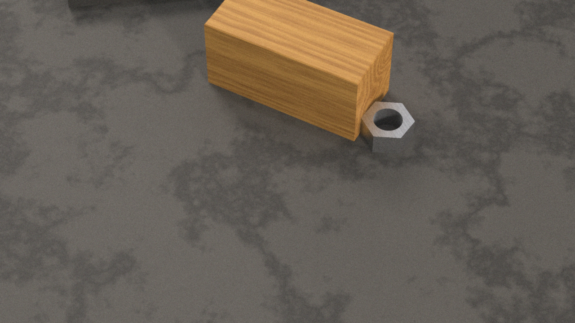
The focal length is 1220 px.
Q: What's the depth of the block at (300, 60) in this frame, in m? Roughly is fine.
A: The z-distance from the camera to the block at (300, 60) is 0.65 metres.
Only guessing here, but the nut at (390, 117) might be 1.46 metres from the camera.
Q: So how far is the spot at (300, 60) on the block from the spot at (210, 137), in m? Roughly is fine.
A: A string stretched from the spot at (300, 60) on the block to the spot at (210, 137) would measure 0.07 metres.
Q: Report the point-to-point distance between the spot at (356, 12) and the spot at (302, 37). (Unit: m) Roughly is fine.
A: In the real scene, the spot at (356, 12) and the spot at (302, 37) are separated by 0.09 metres, point to point.
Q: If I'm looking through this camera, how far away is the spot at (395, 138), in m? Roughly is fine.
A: The spot at (395, 138) has a depth from the camera of 0.66 metres.
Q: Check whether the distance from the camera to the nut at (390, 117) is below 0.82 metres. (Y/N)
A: Y
